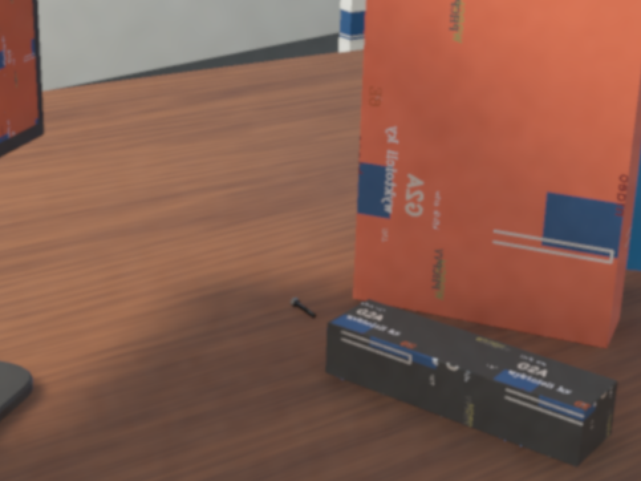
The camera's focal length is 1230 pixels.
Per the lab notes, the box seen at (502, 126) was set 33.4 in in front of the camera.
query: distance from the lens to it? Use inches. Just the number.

33.4

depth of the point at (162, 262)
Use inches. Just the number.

39.2

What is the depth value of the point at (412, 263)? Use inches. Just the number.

35.9

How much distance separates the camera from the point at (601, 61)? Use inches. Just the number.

31.7

